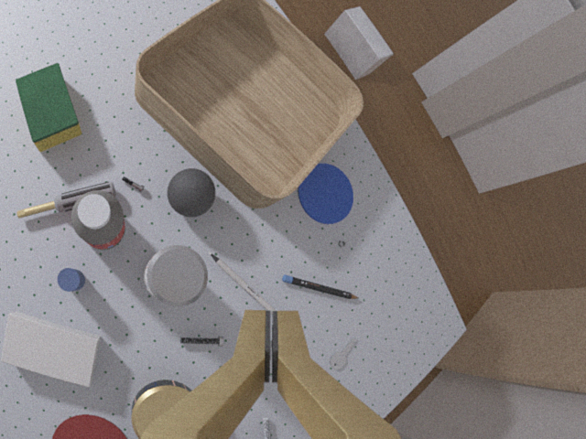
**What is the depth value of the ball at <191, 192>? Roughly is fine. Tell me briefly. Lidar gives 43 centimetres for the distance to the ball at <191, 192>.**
It's 43 centimetres.

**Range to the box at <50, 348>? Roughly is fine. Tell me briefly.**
The camera is 36 centimetres from the box at <50, 348>.

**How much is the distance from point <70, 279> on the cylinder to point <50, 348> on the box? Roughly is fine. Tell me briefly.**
9 centimetres

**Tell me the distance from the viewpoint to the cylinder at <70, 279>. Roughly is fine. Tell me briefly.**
It's 37 centimetres away.

